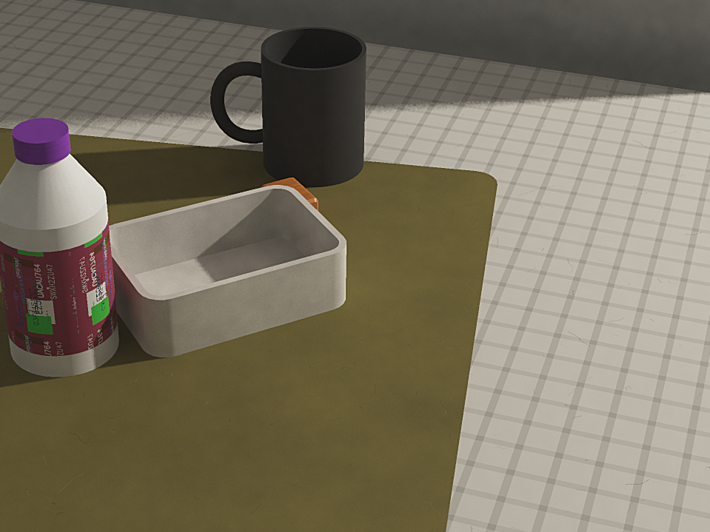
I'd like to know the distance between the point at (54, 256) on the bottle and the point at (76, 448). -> 10.5 cm
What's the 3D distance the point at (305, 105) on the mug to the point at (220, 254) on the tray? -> 12.6 cm
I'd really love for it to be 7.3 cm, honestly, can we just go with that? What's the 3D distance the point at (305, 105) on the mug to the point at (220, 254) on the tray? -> 12.6 cm
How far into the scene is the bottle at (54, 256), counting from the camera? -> 76.3 cm
